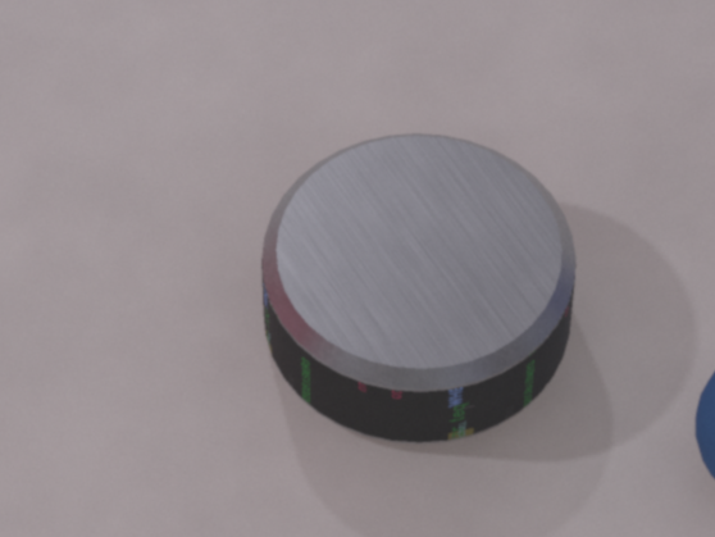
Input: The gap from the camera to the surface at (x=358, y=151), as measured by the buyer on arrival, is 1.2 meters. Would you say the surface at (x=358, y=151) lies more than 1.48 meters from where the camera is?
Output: no
